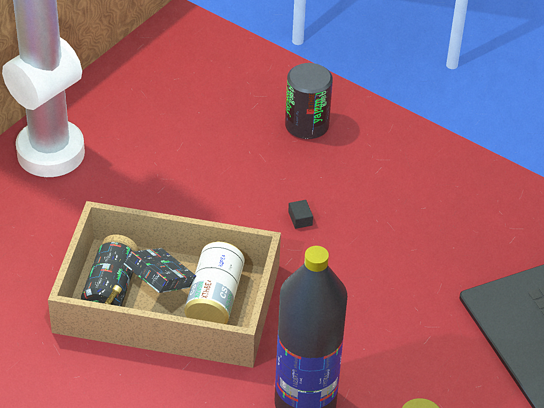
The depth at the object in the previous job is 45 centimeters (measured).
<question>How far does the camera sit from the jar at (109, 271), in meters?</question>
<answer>2.19 m</answer>
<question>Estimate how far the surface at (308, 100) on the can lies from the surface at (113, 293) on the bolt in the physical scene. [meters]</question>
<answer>0.49 m</answer>
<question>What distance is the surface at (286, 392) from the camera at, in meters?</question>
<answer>2.05 m</answer>
